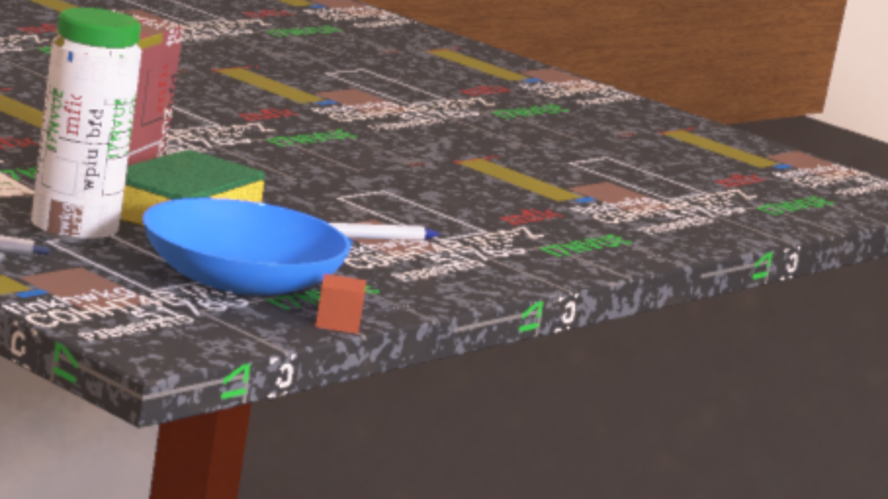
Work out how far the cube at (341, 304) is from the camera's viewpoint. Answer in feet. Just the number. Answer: 5.2
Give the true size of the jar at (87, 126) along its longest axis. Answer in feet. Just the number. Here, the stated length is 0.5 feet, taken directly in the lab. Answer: 0.5
